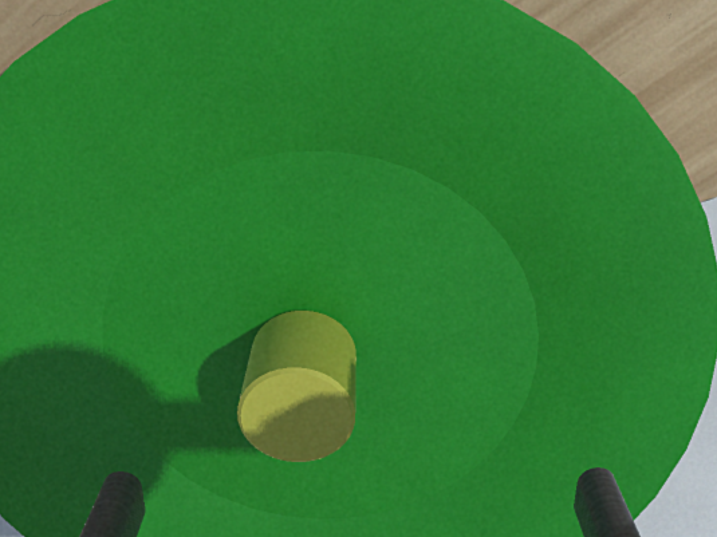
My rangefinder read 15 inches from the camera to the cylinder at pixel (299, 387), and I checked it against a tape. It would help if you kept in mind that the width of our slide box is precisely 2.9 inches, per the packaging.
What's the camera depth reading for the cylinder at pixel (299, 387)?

15 inches

